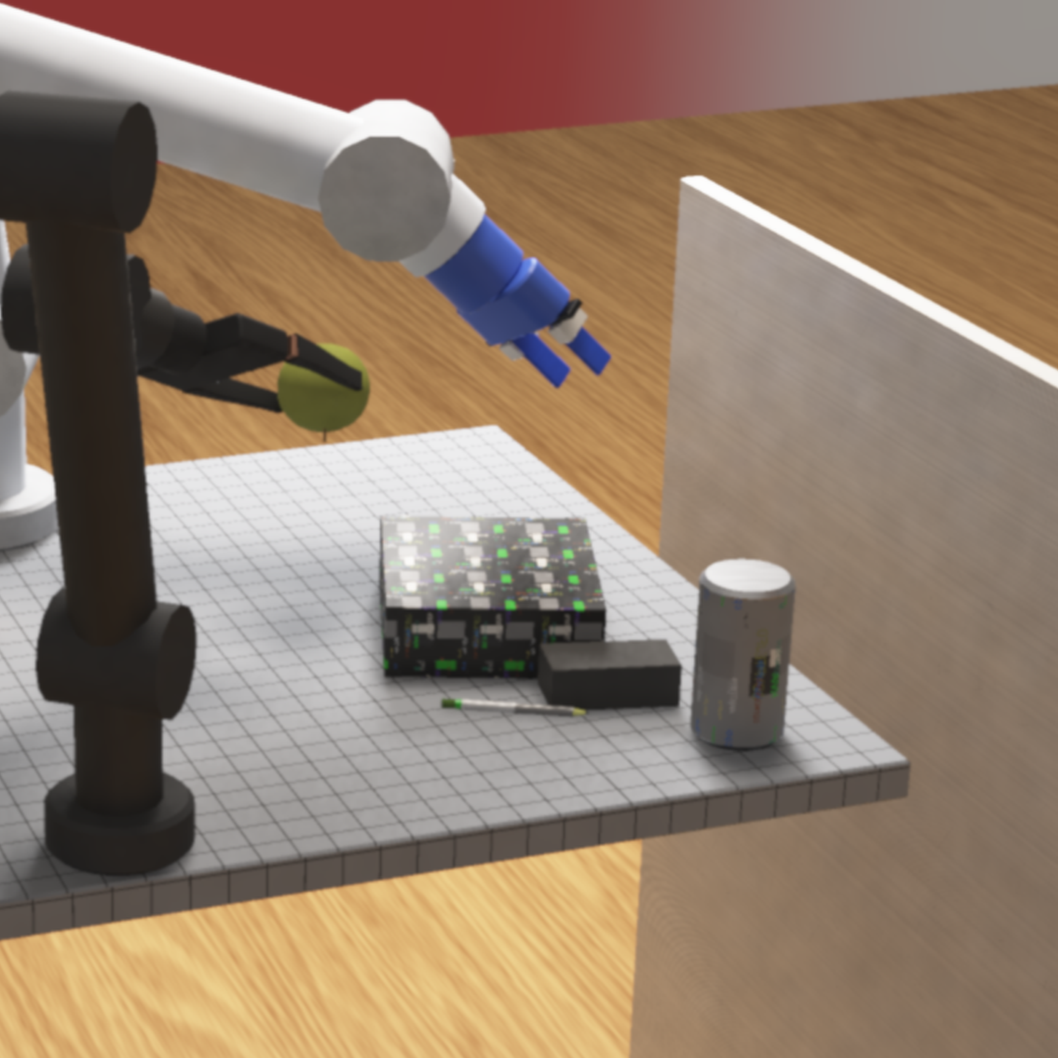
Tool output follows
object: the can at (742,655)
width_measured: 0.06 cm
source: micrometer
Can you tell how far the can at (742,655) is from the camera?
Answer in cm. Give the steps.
0.06 cm can't be right, so I'll go by the picture.
Actual span ≈ 6.5 cm
Edges: (695, 651), (789, 659)
Span in the image = √((789 − 695)² + (659 − 651)²) = 94 px
Focal length ≈ 3020 px
Depth = focal length × actual span ÷ span in the image = 3020 × 6.5 ÷ 94 = 208.8 cm
